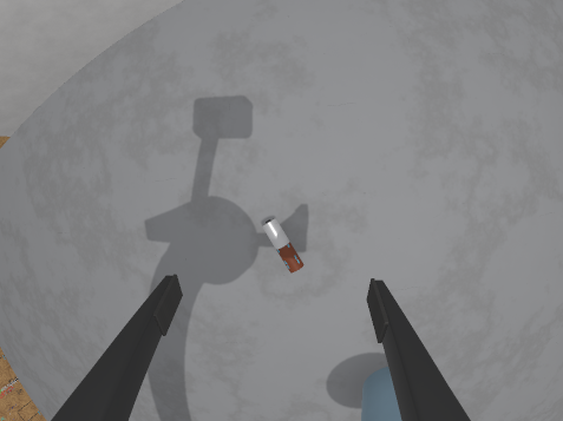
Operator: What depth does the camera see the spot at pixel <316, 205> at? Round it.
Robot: ~0.25 m
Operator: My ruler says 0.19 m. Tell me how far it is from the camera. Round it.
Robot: 0.19 m
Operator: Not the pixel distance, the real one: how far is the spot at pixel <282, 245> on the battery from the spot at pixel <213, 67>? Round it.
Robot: ~0.14 m
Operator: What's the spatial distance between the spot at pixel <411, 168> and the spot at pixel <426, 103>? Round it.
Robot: ~0.05 m
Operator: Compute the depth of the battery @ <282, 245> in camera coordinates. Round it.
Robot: ~0.19 m
